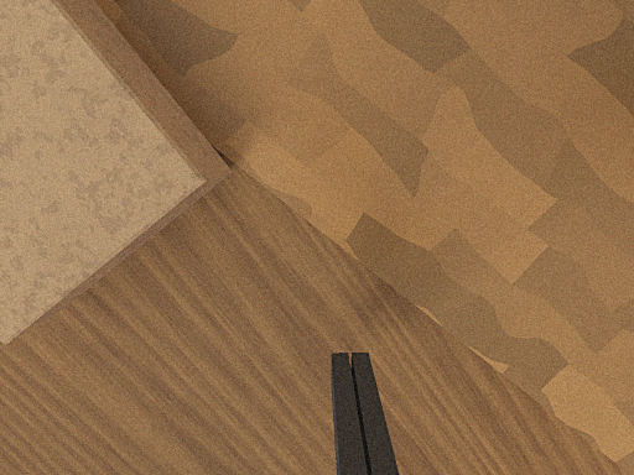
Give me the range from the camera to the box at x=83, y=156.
8.3 cm
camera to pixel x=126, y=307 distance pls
12.3 cm
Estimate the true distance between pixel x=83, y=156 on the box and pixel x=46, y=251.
2.6 cm
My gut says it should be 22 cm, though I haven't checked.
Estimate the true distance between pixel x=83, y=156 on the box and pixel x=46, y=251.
2.6 cm
